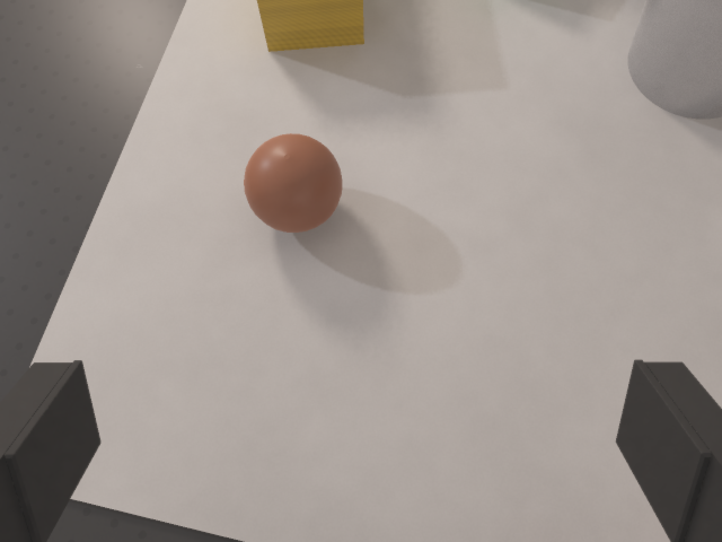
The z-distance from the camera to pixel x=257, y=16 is 334 mm.
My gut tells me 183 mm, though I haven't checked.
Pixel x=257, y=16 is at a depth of 334 mm.
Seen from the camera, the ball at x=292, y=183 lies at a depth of 248 mm.
